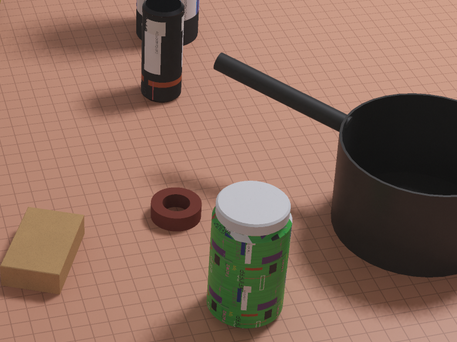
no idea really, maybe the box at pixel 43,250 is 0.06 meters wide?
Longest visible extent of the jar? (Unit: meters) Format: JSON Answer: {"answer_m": 0.15}
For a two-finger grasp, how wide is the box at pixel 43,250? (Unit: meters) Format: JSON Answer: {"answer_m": 0.07}
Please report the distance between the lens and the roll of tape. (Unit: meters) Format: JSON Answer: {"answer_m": 1.4}
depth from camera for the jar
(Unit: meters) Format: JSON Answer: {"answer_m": 1.22}
